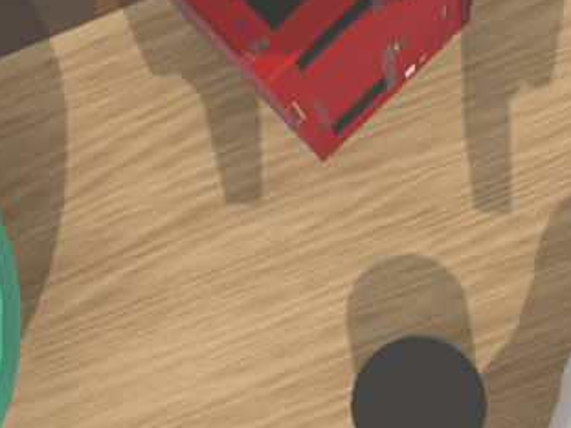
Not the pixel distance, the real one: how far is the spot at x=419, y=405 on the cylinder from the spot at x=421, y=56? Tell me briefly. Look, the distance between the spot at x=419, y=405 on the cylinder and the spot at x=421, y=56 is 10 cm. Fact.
According to the information above, 10 cm.
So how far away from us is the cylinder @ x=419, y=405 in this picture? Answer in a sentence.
That's 17 cm.
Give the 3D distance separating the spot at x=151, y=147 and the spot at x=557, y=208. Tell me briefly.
13 cm
